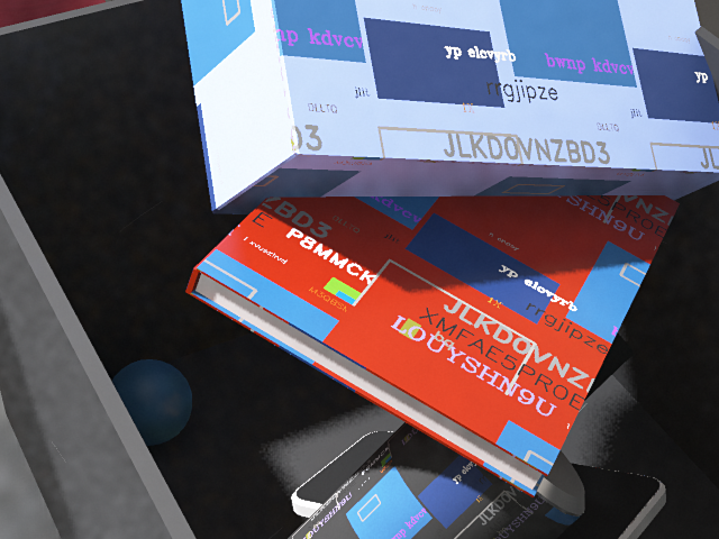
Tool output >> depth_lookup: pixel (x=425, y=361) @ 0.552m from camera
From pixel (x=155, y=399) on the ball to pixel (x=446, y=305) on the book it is 0.286m.
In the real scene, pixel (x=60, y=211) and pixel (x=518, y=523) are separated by 0.358m, point to point.
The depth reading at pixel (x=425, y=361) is 0.552m.
